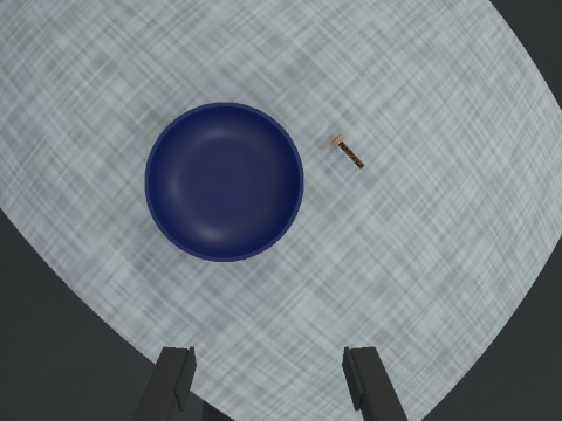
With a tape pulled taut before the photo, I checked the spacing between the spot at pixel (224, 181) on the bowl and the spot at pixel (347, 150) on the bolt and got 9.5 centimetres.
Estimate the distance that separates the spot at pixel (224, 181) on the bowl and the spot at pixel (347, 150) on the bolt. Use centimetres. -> 9.5 centimetres
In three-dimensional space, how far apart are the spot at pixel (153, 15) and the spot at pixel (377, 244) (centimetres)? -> about 26.2 centimetres
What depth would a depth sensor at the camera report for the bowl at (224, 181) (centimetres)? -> about 23.6 centimetres
